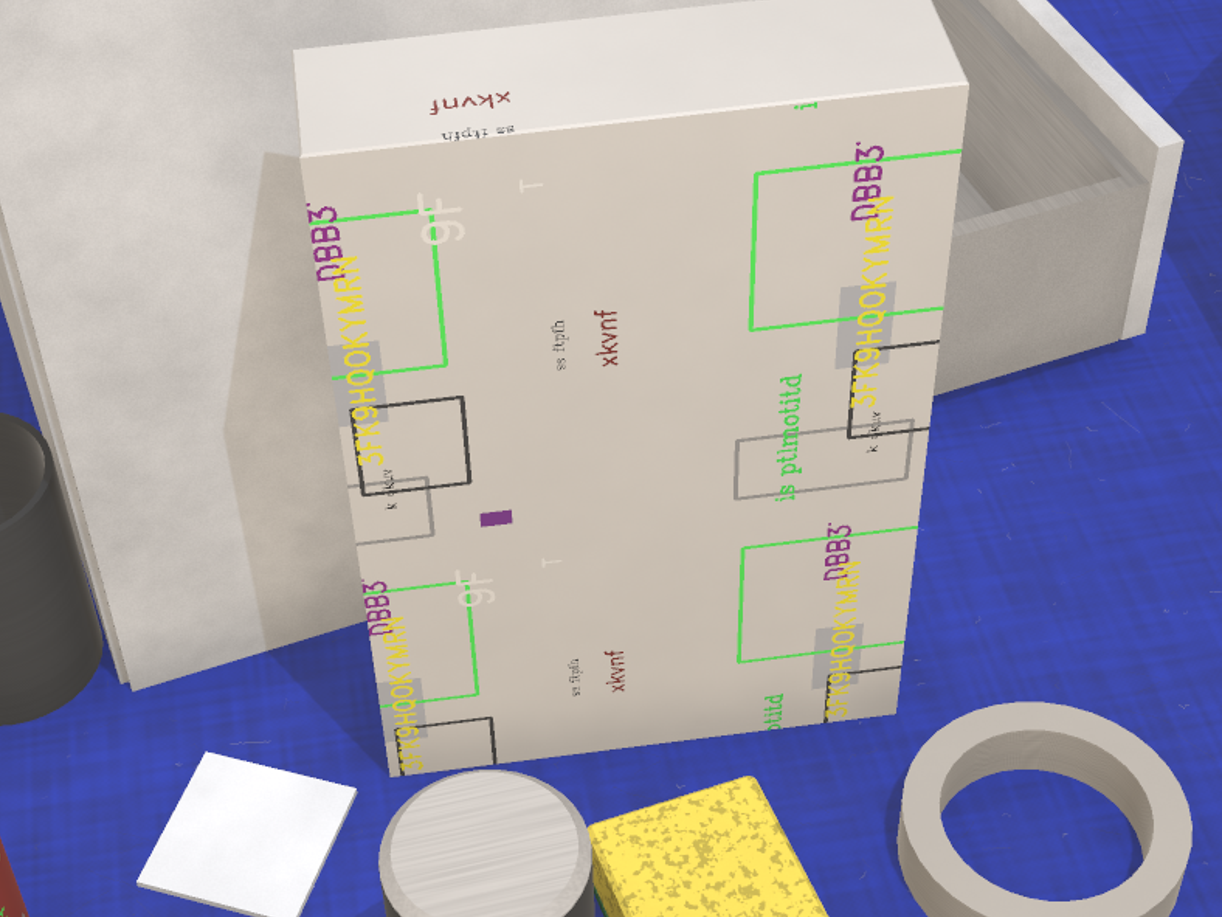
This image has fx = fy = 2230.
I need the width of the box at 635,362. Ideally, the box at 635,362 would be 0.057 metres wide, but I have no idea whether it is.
0.198 metres

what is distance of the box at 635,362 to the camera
0.719 metres

